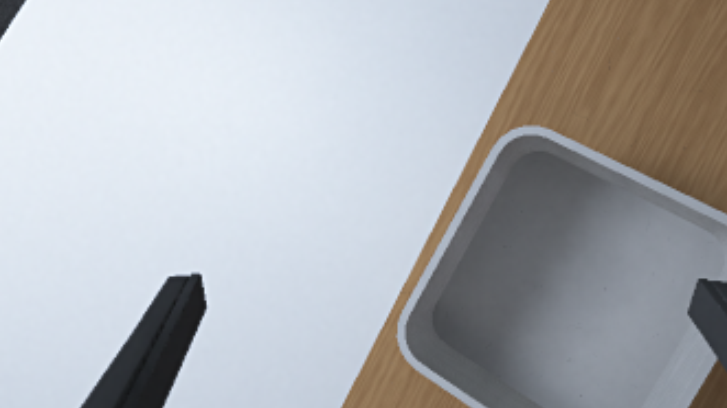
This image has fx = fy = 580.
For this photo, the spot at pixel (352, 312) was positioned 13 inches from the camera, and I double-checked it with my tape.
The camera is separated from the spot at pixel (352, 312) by 13 inches.
